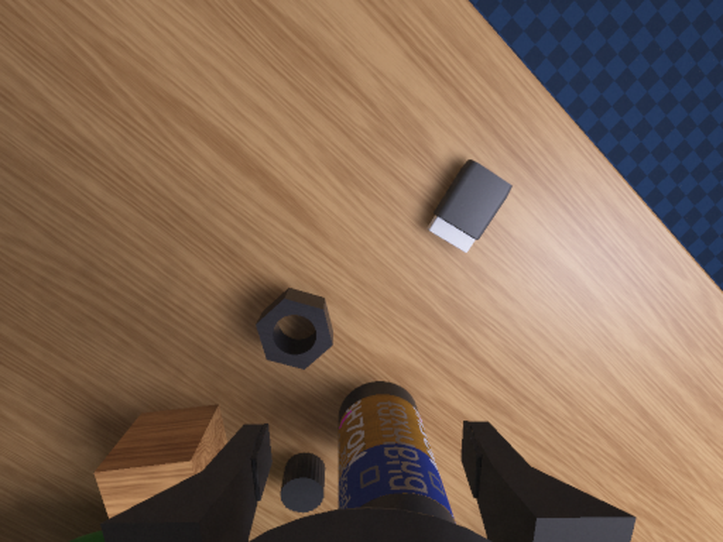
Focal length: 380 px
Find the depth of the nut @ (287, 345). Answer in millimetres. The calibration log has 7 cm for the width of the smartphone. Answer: 224
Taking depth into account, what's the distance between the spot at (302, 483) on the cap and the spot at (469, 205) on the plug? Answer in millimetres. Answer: 196
